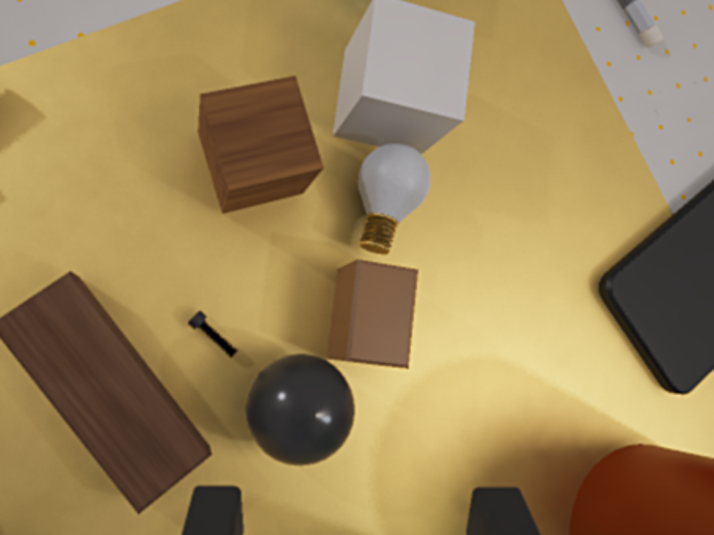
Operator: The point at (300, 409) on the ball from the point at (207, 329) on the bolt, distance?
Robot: Just about 5.6 cm.
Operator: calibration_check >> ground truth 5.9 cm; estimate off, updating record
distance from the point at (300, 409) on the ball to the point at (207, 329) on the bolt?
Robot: It's 5.9 cm.
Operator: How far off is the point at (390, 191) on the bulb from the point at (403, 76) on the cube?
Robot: Straight line: 4.7 cm.
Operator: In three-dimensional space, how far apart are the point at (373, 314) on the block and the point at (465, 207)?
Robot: Straight line: 8.9 cm.
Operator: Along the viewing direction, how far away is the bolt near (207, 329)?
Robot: The depth is 23 cm.
